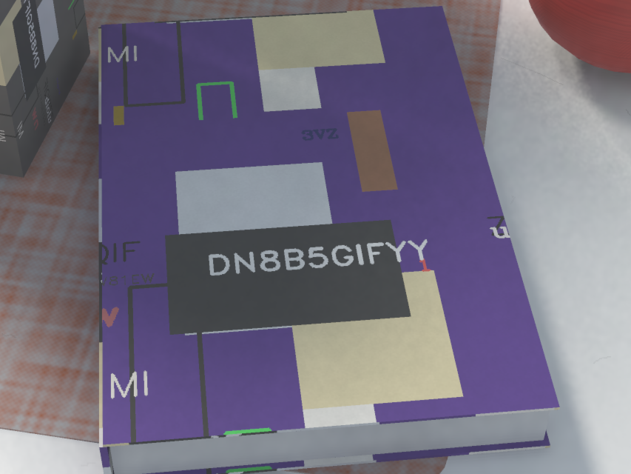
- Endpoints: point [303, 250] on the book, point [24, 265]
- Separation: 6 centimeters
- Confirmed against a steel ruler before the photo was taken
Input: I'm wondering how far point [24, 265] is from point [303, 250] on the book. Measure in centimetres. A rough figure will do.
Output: 6 centimeters
